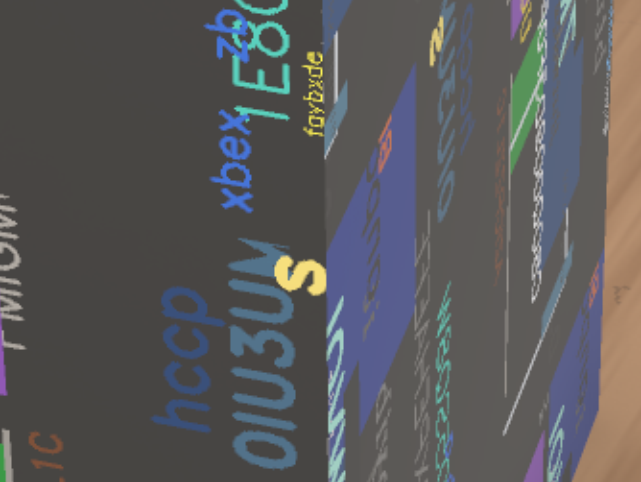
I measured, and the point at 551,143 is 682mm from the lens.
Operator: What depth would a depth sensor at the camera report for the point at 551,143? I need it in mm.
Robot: 682mm
